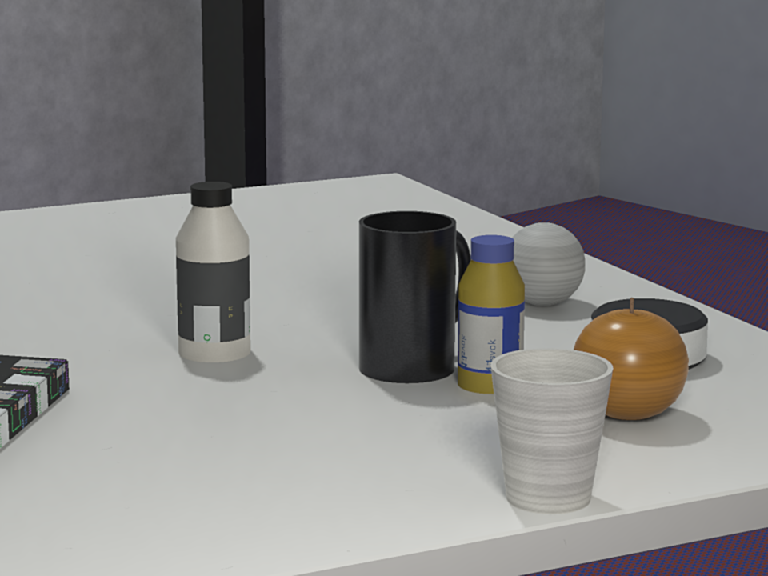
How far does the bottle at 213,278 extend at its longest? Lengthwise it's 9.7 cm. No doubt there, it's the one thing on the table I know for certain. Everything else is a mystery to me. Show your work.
Actual size ≈ 9.7 cm (given)
No estimate is needed, so the answer is 9.7 cm.
